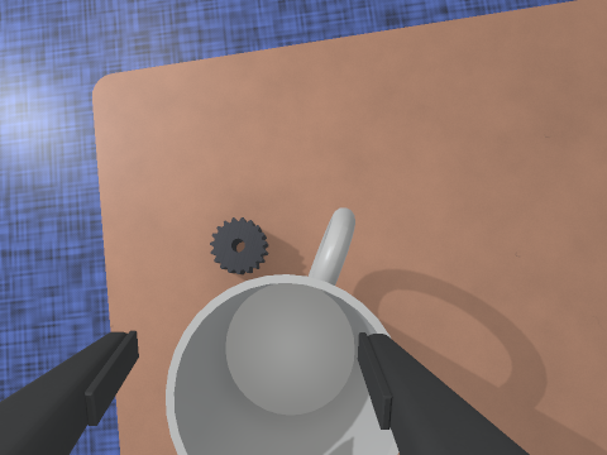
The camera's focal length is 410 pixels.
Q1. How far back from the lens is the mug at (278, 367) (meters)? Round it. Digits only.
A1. 0.24

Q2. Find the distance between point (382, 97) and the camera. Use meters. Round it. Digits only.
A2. 0.27

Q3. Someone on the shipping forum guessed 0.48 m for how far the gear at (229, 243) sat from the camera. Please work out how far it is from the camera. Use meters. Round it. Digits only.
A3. 0.24

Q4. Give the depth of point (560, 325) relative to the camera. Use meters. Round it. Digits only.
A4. 0.25

